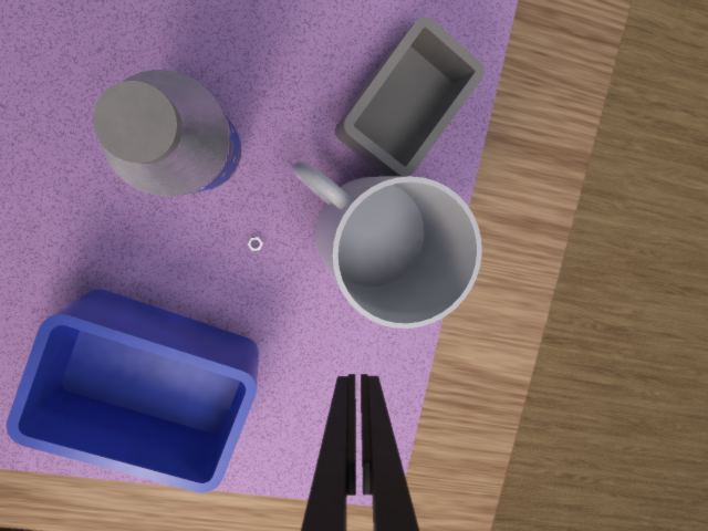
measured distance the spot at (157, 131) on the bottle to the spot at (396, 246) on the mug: 9.5in
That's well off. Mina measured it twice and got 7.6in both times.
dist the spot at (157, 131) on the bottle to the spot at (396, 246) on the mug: 7.6in
